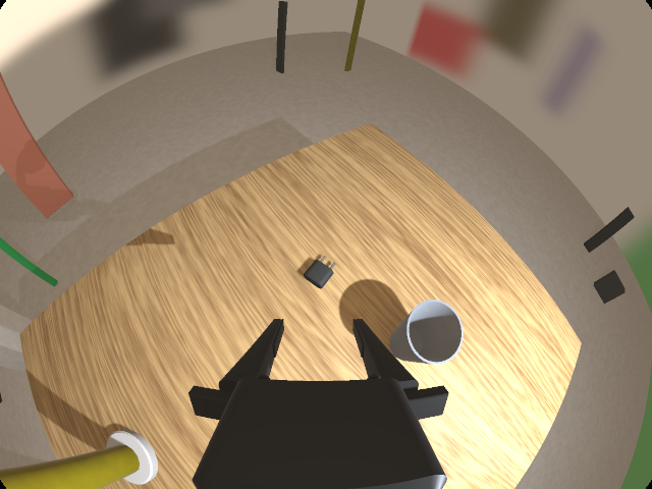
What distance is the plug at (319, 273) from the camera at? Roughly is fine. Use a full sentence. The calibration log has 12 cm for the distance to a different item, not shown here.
The distance between the lens and the plug at (319, 273) is 37 cm.
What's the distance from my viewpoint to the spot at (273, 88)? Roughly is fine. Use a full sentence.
The range from the camera to the spot at (273, 88) is 234 cm.
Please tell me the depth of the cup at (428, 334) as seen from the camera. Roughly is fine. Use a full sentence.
The camera is separated from the cup at (428, 334) by 34 cm.
